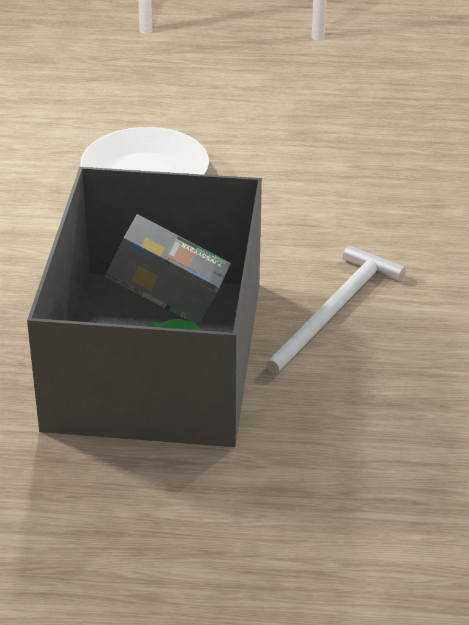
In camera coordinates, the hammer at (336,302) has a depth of 2.4 meters.
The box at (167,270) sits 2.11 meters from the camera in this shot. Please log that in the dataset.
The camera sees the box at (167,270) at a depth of 2.11 meters.
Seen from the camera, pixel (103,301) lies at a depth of 2.32 meters.
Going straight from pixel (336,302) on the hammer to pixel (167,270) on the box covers 0.32 meters.
